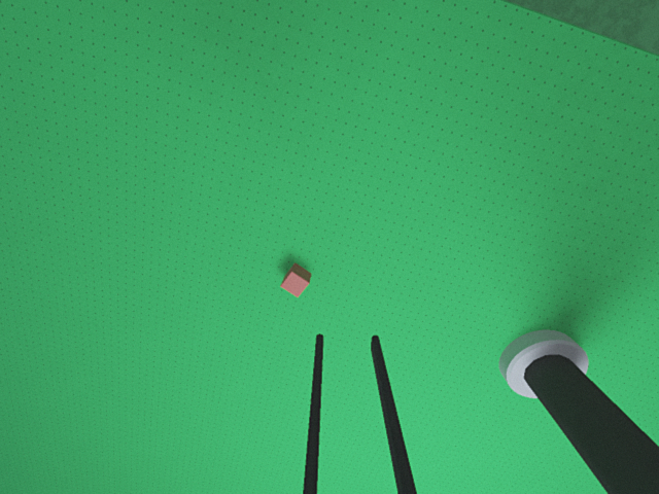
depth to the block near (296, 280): 284 mm.
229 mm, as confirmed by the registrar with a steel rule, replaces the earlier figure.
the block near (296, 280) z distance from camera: 229 mm.
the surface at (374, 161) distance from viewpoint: 208 mm.
